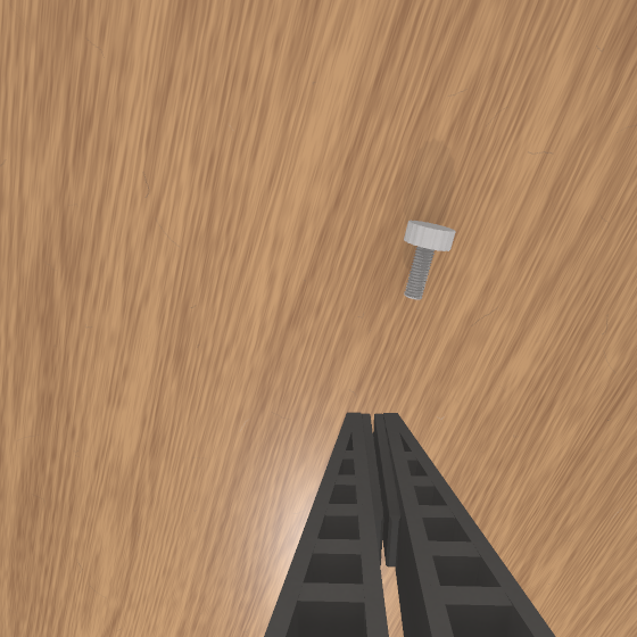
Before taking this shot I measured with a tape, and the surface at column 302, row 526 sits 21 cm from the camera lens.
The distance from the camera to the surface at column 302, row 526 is 21 cm.
